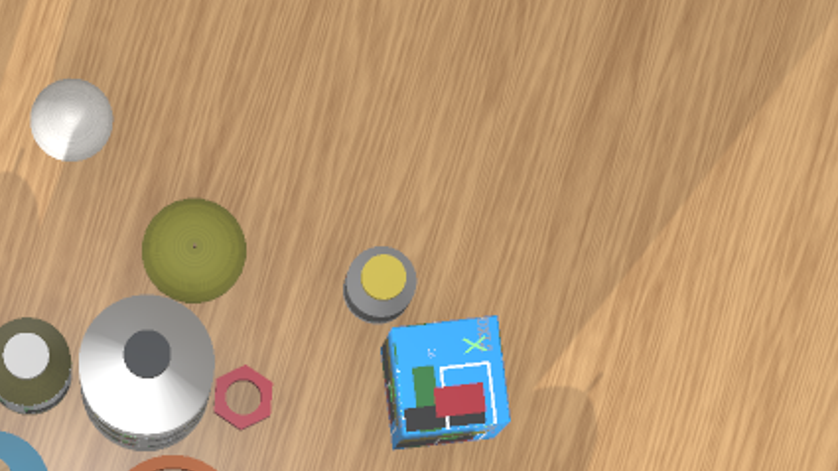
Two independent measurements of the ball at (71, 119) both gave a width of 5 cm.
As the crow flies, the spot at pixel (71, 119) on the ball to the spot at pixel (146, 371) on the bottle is 29 cm.
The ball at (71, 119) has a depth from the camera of 370 cm.
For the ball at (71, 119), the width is 5 cm.
